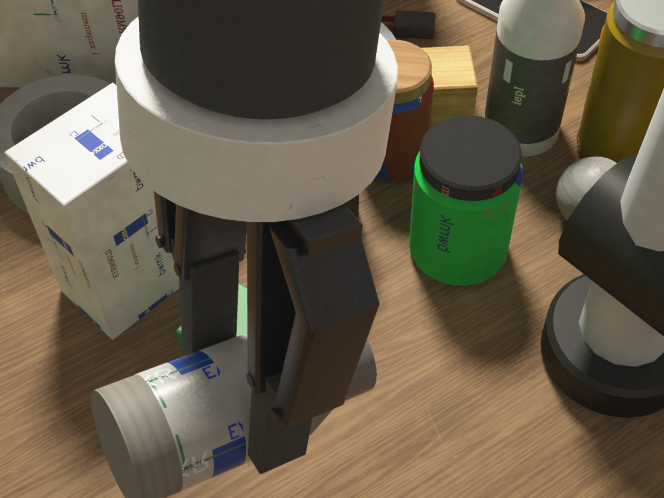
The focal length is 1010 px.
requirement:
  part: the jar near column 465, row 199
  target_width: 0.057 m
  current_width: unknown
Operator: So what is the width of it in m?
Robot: 0.073
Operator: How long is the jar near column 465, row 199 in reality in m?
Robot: 0.127
